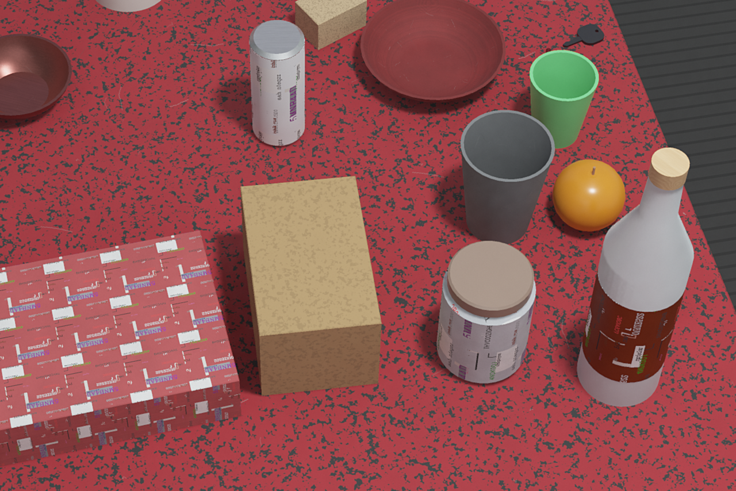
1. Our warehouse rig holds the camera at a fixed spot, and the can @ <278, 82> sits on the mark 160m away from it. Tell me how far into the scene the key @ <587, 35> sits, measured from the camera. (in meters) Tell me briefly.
Roughly 1.9m from the viewpoint.
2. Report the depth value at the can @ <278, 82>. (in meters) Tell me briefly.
160m can't be right. It looks like about 1.72m.
